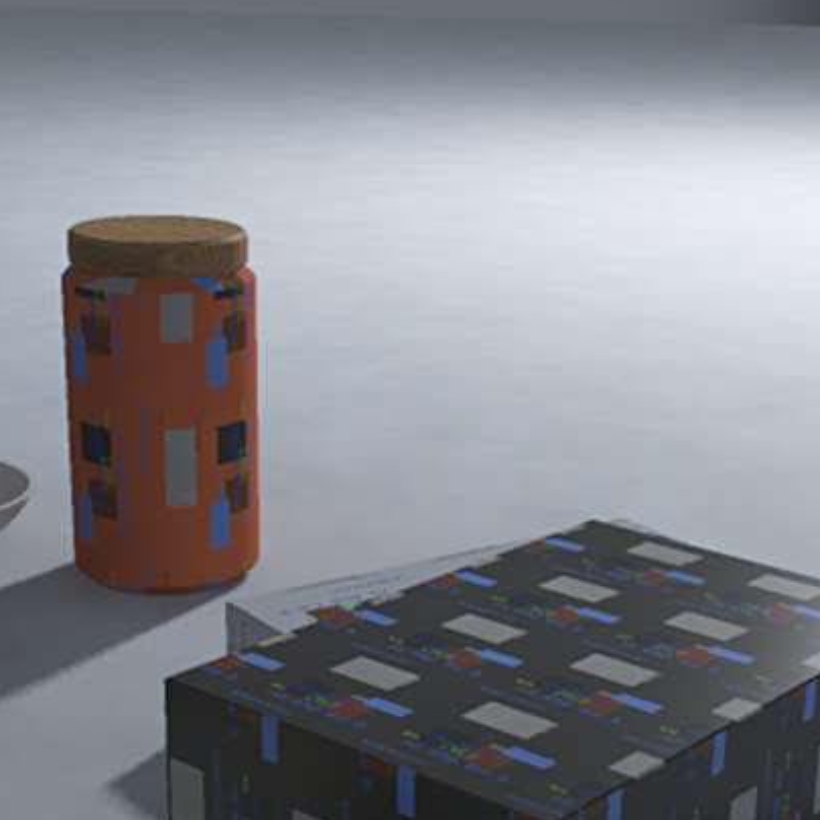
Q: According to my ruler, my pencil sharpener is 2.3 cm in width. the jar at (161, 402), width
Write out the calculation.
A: Distance ≈ 80.8 cm
Edges: (67, 406), (256, 404)
Span in the image = √((256 - 67)² + (406 - 404)²) = 189 px
Focal length ≈ 1910 px
Physical span = distance · span in the image / focal length = 80.8 · 189 / 1910 = 8.0 cm
